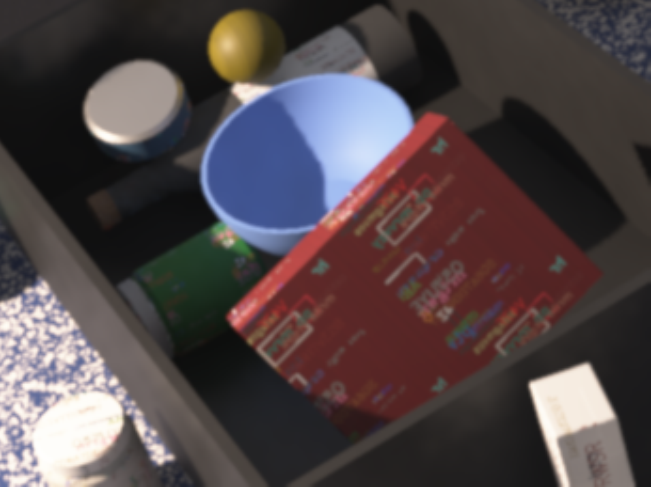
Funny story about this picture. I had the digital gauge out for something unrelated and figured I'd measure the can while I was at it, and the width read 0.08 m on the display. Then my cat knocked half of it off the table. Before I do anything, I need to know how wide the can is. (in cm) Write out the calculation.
Actual span = 8.0 cm (as stated)
No estimate is needed, so the answer is 8.0 cm.
